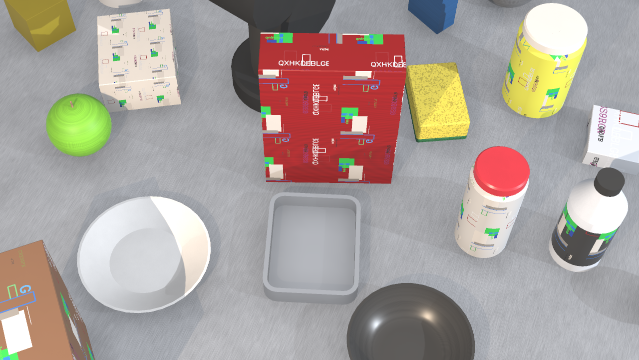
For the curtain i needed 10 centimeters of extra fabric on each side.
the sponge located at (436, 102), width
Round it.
Approx. 7 centimeters.
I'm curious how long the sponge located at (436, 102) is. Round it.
Approx. 11 centimeters.
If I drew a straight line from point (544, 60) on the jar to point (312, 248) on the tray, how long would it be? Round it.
Approx. 37 centimeters.
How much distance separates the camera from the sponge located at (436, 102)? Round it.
Approx. 117 centimeters.
